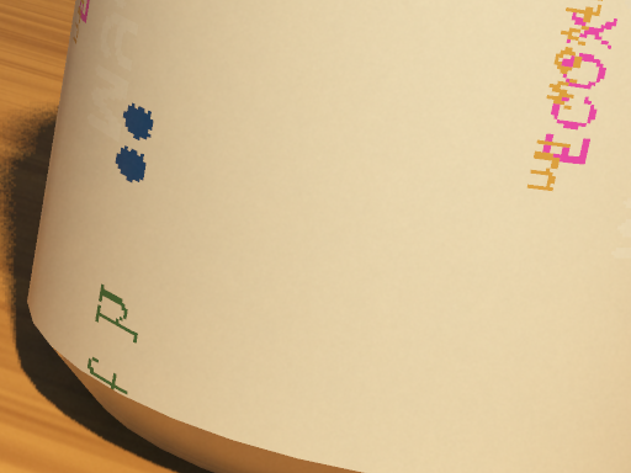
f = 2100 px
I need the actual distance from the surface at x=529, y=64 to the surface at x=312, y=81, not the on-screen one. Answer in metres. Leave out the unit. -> 0.017
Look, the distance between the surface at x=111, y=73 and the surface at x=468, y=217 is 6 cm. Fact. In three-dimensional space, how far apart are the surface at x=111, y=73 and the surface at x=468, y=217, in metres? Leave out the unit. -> 0.06
